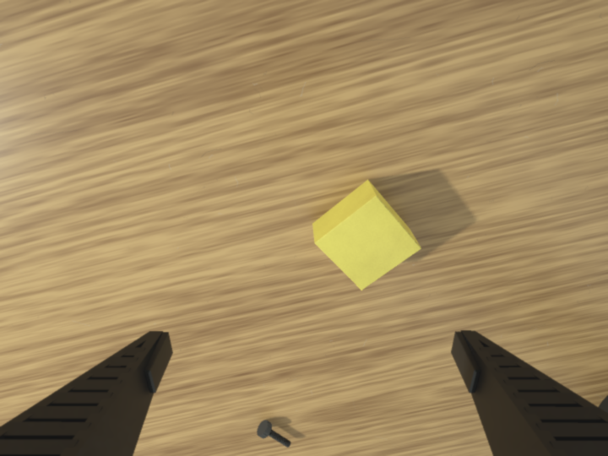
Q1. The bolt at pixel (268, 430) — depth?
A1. 339 mm

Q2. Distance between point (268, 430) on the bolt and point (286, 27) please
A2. 315 mm

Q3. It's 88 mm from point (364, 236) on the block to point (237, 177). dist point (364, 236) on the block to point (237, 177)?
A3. 88 mm

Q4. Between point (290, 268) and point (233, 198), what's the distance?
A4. 66 mm

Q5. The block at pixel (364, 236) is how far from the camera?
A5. 236 mm

